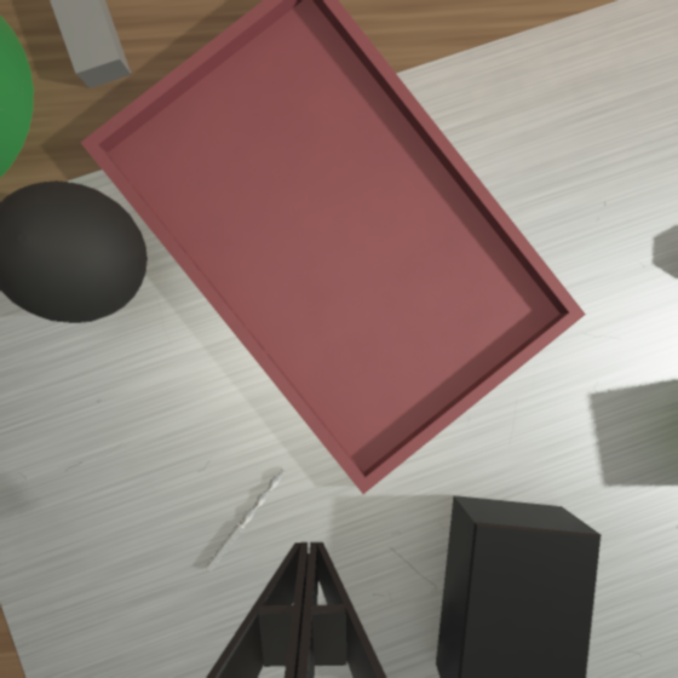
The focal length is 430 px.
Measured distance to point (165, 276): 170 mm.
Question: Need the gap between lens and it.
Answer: 170 mm

